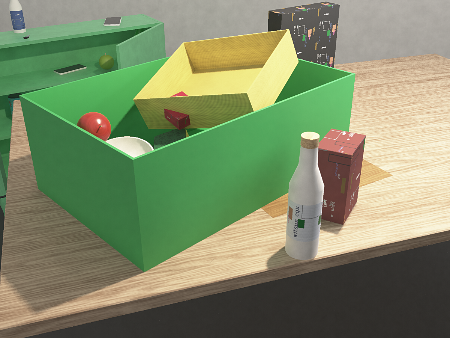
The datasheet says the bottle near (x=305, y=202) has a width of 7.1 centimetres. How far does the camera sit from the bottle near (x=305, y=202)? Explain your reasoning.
True span ≈ 7.1 cm (given)
Opposite edges: (288, 194), (323, 196)
Span in the image = √((323 − 288)² + (196 − 194)²) = 35 px
Focal length ≈ 520 px
Depth = focal length × true span / span in the image = 520 × 7.1 / 35 = 105.5 cm
